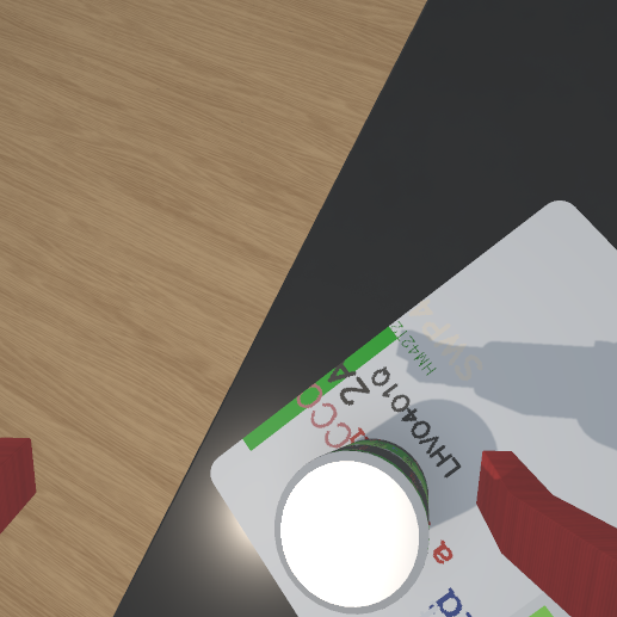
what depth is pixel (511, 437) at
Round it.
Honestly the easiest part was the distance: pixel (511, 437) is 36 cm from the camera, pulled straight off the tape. The depth is 36 cm.
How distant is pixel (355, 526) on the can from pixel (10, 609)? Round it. I get 142 cm.
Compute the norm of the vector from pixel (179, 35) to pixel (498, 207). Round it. It comes to 137 cm.
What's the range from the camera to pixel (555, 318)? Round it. That's 37 cm.
